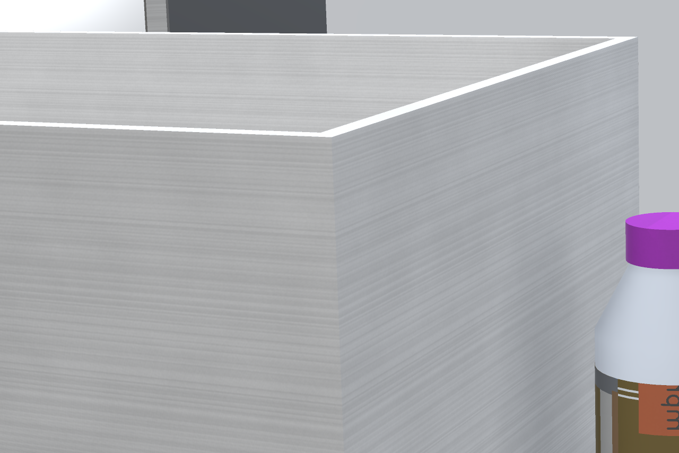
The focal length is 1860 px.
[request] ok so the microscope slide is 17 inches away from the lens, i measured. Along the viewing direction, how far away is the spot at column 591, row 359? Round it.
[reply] 27 inches
